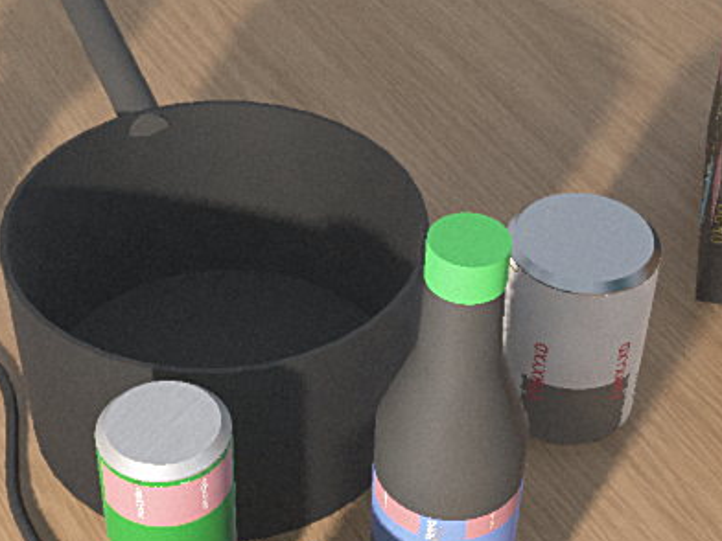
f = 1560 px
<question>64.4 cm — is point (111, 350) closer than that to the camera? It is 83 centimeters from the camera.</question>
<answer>nope</answer>
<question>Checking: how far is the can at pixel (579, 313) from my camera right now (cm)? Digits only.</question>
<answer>72.8</answer>
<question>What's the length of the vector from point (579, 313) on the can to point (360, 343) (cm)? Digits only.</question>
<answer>11.1</answer>
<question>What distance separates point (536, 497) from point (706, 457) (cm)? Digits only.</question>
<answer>9.3</answer>
